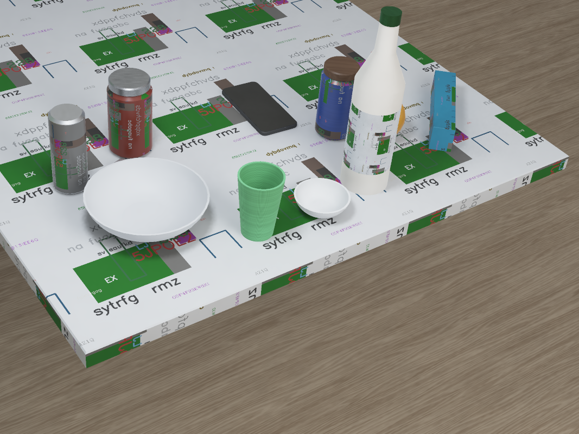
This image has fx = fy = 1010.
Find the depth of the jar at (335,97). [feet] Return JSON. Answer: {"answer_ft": 5.4}
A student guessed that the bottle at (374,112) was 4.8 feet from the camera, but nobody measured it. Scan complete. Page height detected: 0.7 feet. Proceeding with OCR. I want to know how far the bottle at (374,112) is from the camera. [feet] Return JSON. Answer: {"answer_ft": 4.9}
